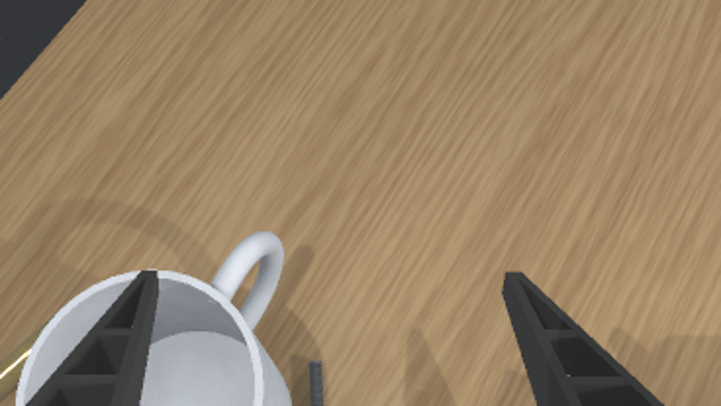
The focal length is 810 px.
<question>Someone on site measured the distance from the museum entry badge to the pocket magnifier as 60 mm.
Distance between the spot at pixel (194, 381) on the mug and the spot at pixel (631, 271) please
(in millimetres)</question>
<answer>Estimated: 198 mm.</answer>
